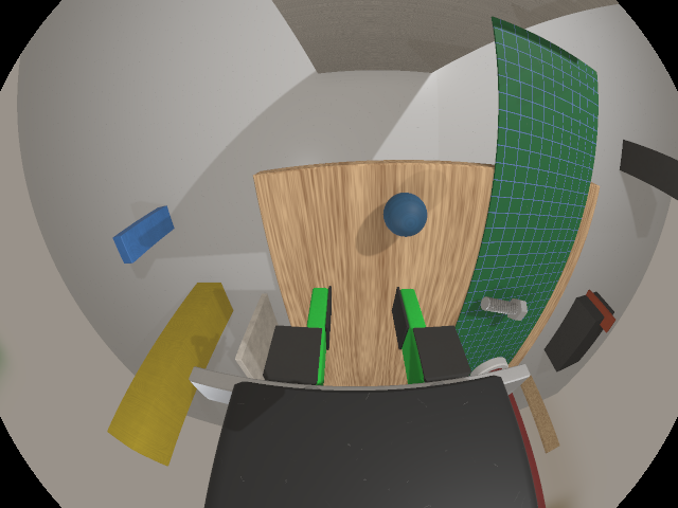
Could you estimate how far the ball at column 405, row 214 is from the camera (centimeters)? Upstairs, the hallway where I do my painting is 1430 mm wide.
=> 19.6
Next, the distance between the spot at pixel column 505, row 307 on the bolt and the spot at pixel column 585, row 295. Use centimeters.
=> 263.5
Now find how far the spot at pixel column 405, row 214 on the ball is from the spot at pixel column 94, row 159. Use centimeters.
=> 213.7
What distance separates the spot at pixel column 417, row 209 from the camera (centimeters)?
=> 19.6
